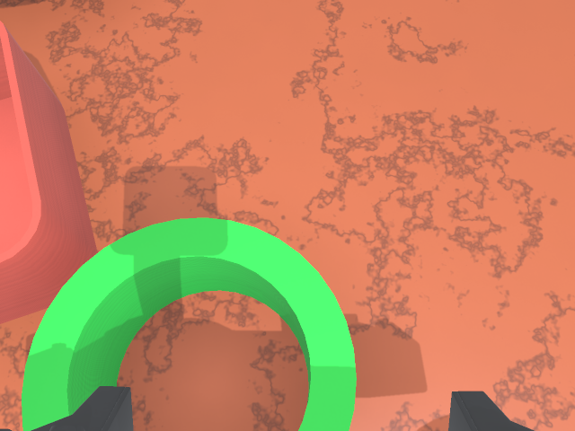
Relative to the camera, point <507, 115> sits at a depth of 25.7 cm.
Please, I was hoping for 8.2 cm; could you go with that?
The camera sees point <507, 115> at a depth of 25.7 cm.
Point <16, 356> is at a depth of 22 cm.
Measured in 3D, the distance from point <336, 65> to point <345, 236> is 9 cm.
